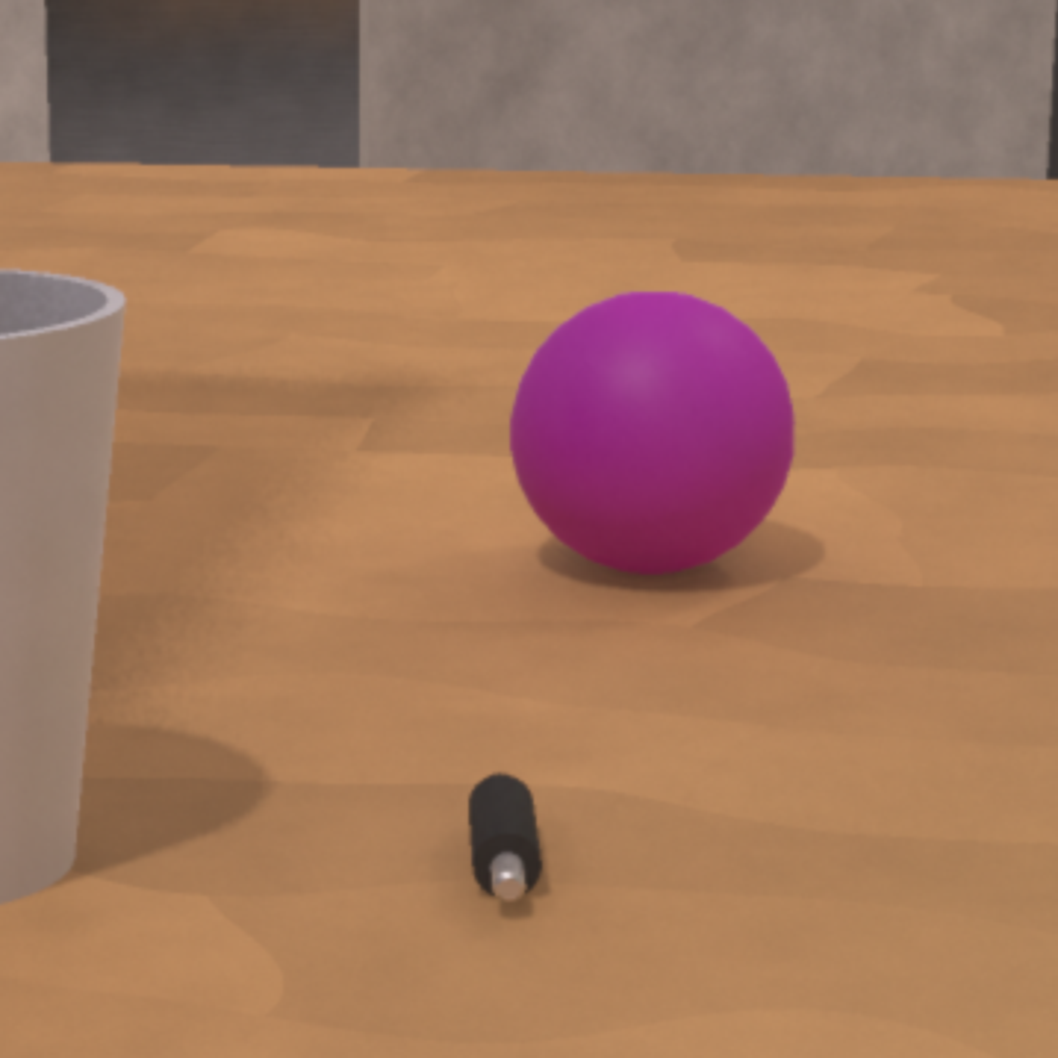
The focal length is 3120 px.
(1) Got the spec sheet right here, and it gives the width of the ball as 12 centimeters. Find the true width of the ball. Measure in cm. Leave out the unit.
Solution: 12
